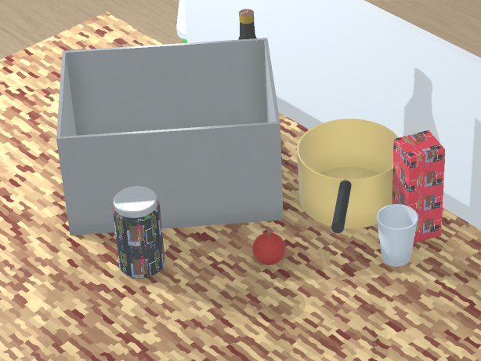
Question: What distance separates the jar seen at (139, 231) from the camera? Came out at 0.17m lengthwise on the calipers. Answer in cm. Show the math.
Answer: True span ≈ 17.0 cm (given)
Opposite edges: (133, 187), (144, 277)
Apparent span = √((144 − 133)² + (277 − 187)²) = 91 px
Focal length ≈ 1470 px
Distance = focal length × true span / apparent span = 1470 × 17.0 / 91 = 274.6 cm
